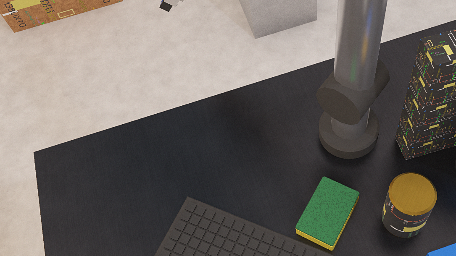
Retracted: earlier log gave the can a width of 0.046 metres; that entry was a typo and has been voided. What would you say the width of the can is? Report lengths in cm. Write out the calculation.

Distance ≈ 82.1 cm
Opposite edges: (387, 194), (429, 215)
Span in pixels = sqrt((429 - 387)^2 + (215 - 194)^2) = 47 px
Focal length ≈ 530 px
Actual span = distance * span in pixels / focal length = 82.1 * 47 / 530 = 7.3 cm
